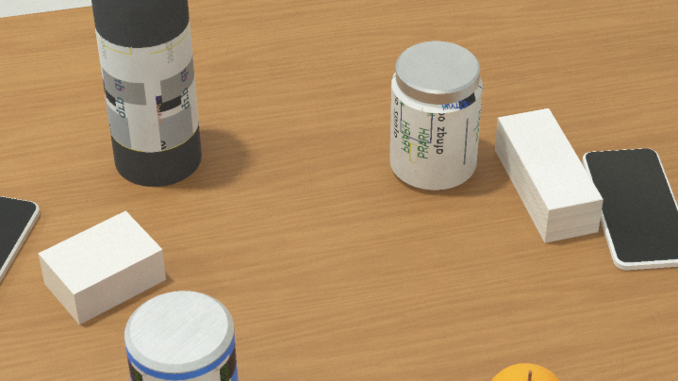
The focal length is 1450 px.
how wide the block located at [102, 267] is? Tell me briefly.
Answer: I'd estimate 0.09 m.
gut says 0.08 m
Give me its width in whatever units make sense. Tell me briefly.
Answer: Around 0.09 m, I'd say.
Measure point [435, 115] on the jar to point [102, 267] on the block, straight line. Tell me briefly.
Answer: I get 0.29 m.
